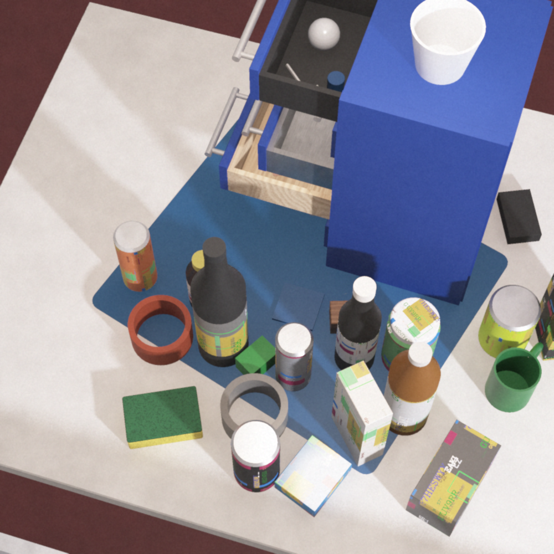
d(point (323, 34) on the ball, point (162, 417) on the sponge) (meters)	0.6
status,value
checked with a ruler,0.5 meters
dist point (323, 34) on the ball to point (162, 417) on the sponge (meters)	0.5
